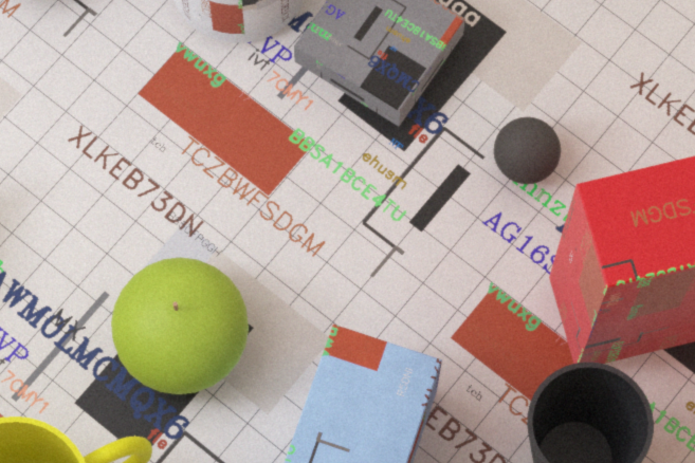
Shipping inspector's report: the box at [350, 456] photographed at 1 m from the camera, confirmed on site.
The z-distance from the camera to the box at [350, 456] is 1 m.
